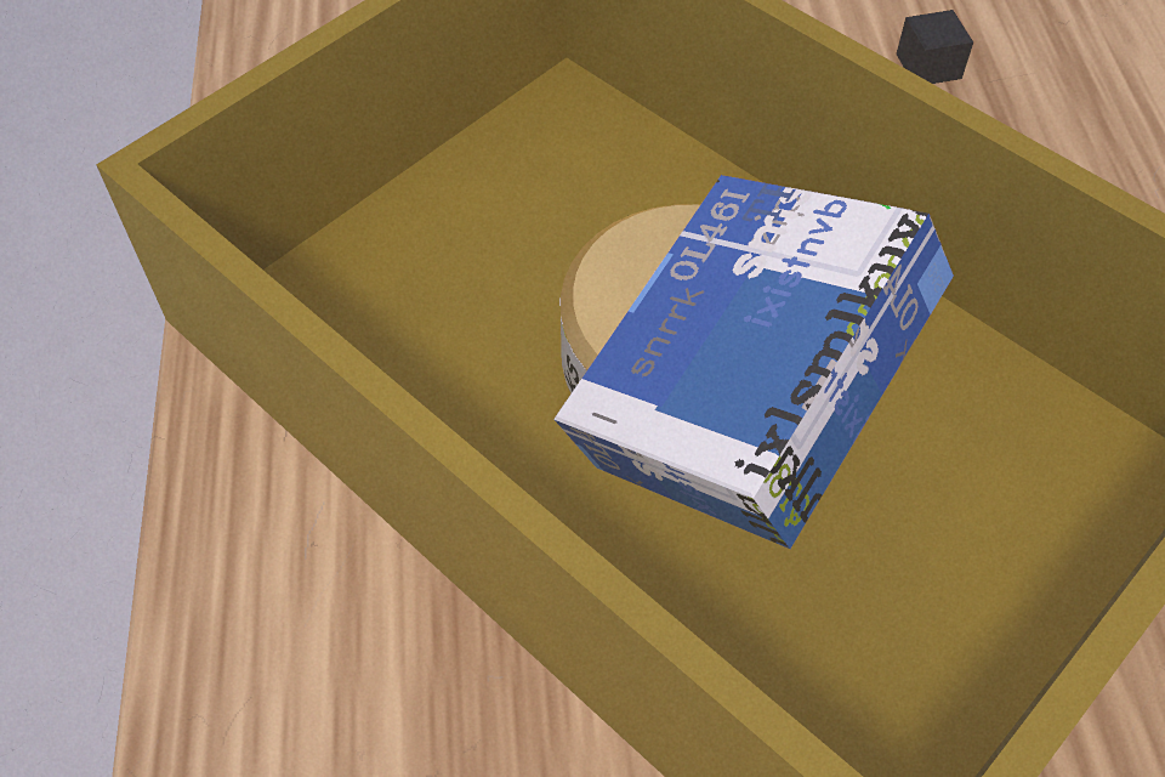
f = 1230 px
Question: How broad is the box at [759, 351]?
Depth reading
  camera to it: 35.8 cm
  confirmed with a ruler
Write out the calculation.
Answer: Distance from the camera = 35.8 cm (given)
Endpoints: (653, 274), (874, 407)
Size in the image = sqrt((874 - 653)**2 + (407 - 274)**2) = 258 px
Physical size = distance from the camera * size in the image / focal length = 35.8 * 258 / 1230 = 7.5 cm
